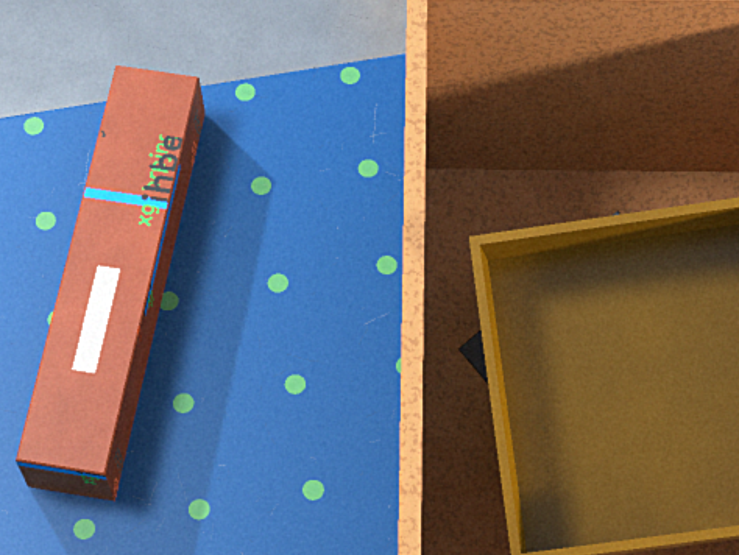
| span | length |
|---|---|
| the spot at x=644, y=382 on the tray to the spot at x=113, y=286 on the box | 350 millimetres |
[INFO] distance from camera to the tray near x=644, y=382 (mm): 1219
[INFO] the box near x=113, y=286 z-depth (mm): 1380
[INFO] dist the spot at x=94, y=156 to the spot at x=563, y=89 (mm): 298
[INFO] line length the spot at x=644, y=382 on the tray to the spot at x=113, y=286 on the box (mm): 350
